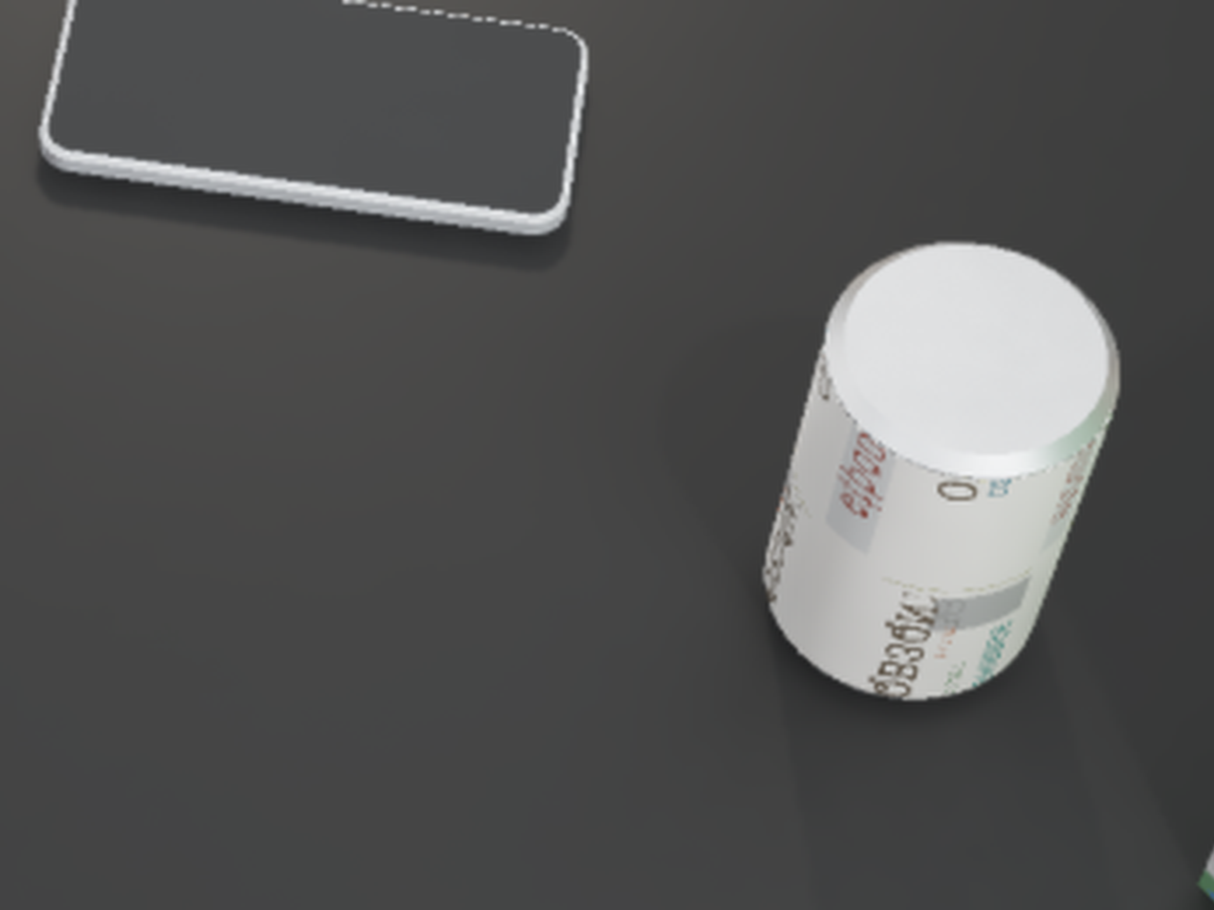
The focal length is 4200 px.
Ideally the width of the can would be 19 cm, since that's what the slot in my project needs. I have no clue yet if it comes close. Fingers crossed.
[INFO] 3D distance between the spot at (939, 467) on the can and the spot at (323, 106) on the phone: 26 cm
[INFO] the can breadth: 7 cm
